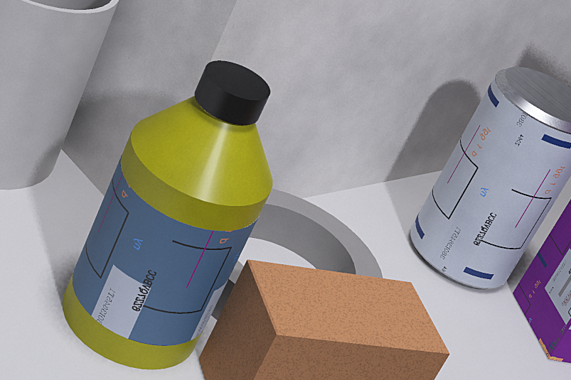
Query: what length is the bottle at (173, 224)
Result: 0.146 m
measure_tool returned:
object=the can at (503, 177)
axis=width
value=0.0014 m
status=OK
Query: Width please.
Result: That 0.0014 m doesn't fit this picture. I'd estimate 0.064 m.
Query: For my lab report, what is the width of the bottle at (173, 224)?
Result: 0.064 m
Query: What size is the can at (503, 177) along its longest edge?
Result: 0.133 m
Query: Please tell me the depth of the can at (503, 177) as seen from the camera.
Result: 0.703 m
